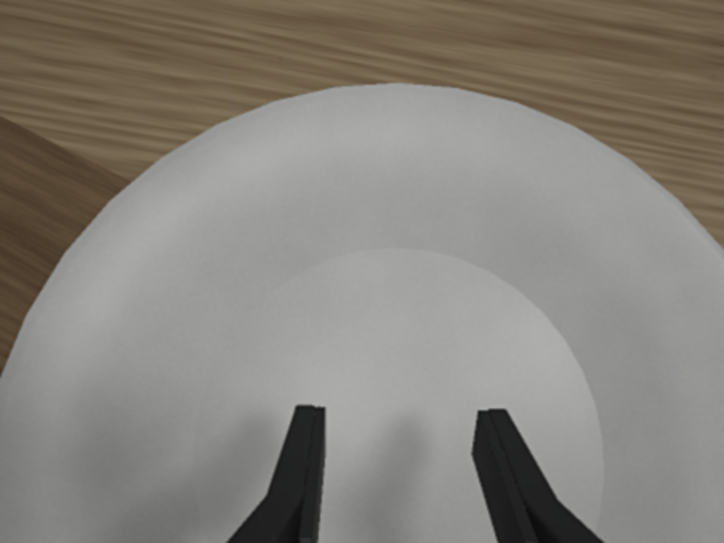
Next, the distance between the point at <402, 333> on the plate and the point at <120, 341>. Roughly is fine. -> 7 cm
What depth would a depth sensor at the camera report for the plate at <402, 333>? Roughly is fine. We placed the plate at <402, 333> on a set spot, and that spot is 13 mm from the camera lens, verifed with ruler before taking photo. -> About 13 cm, going by the photo. Is 13 mm a typo?
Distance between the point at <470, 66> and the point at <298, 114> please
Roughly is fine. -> 6 cm
